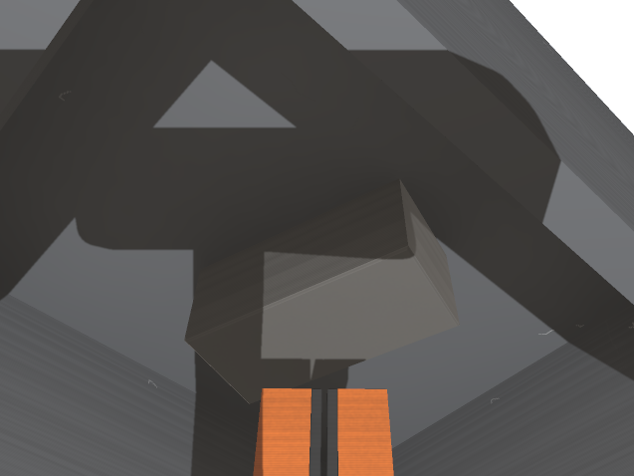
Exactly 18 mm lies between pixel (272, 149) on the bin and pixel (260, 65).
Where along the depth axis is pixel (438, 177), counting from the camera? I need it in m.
approx. 0.141 metres
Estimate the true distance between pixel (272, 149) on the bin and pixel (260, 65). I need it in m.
0.018 metres
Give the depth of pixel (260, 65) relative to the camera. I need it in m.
approx. 0.127 metres
